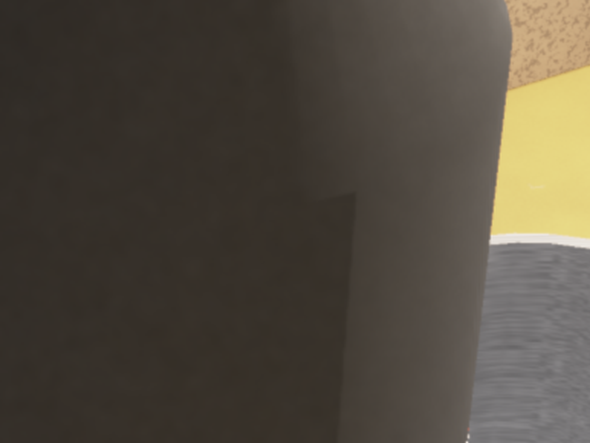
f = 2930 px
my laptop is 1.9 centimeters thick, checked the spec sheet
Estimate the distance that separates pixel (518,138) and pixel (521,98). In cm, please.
~1.8 centimeters
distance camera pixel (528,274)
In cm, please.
~61.5 centimeters
